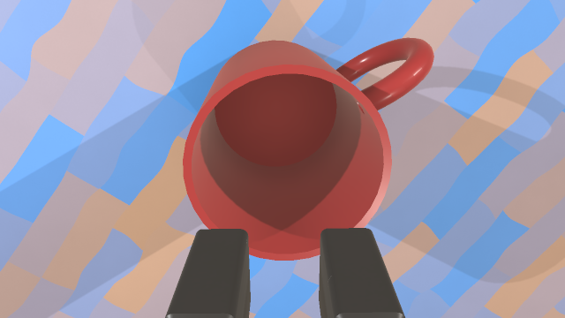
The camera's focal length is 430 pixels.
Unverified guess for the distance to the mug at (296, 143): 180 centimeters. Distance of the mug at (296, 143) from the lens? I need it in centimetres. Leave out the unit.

25.4

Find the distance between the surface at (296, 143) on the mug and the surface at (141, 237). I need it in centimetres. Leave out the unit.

11.4

